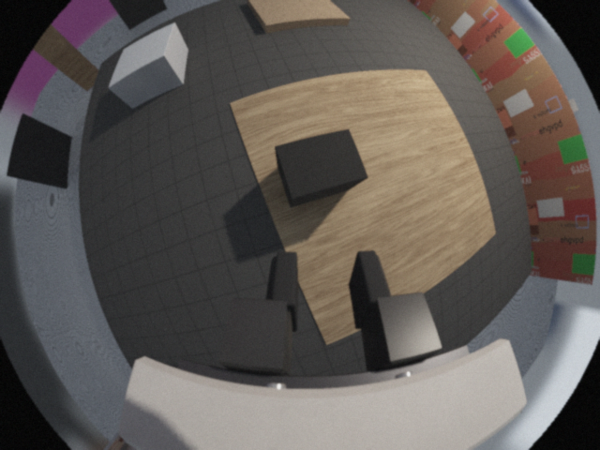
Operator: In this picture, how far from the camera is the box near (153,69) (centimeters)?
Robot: I'd say 17.2 centimetres.
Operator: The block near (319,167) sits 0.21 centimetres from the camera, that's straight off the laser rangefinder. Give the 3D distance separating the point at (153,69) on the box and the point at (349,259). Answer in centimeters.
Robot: Around 39.6 centimetres, point to point.
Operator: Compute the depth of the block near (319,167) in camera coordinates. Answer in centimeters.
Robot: About 17.5 centimetres, going by the photo. Is 0.21 centimetres a typo?
